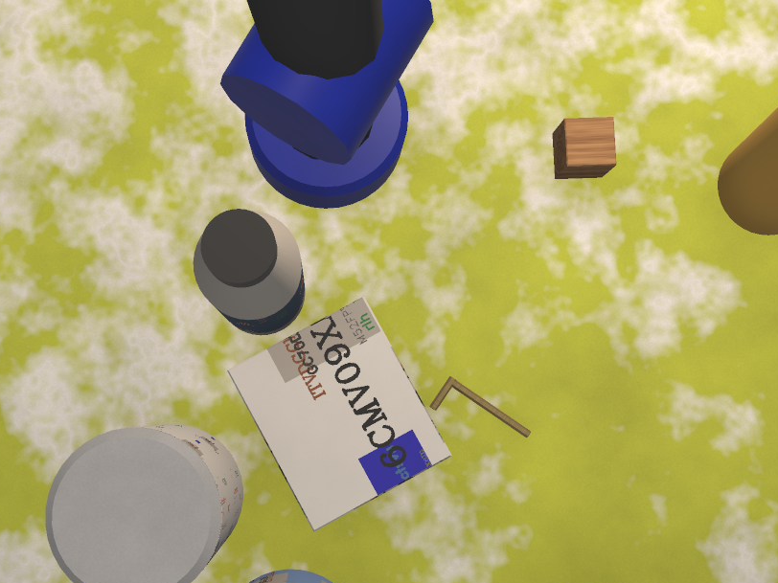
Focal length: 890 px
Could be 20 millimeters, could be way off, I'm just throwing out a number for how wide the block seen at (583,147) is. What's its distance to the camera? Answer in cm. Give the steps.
Real size ~ 3.2 cm
Endpoints: (552, 149), (614, 146)
Apparent size = sqrt((614 - 552)**2 + (149 - 146)**2) = 62 px
Distance from the camera = focal length * real size / apparent size = 890 * 3.2 / 62 = 45.9 cm
